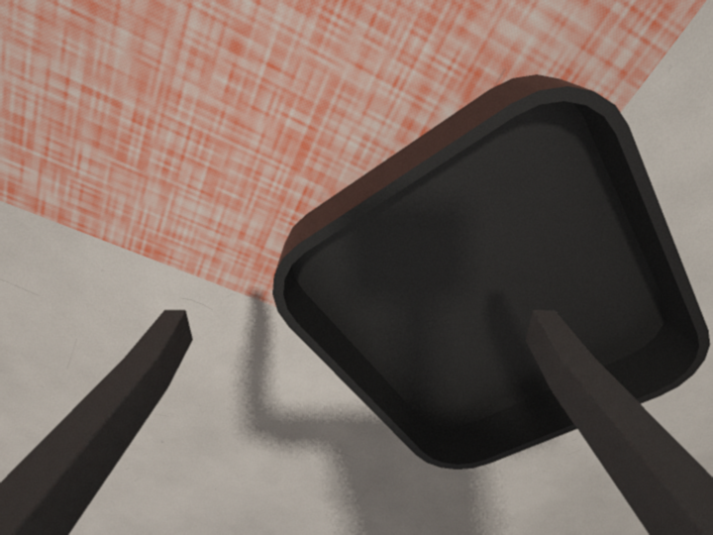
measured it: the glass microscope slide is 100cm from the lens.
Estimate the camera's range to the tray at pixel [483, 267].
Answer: approx. 17.2cm
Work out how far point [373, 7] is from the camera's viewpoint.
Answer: approx. 13cm
